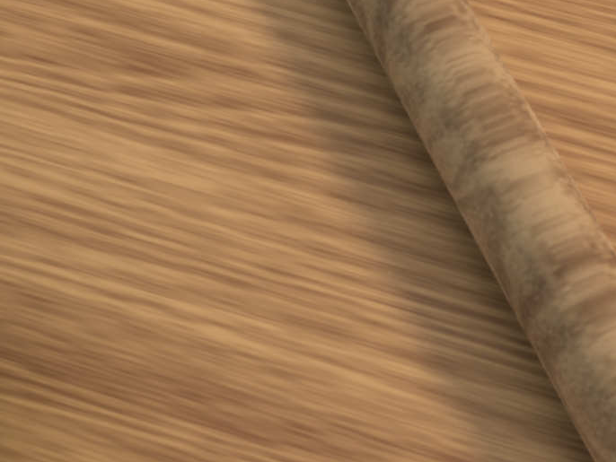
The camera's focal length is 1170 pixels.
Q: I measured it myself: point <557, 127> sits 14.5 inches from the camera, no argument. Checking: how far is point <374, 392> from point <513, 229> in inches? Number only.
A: 2.4
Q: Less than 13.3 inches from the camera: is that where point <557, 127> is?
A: No
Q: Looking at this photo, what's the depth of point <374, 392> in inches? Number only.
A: 13
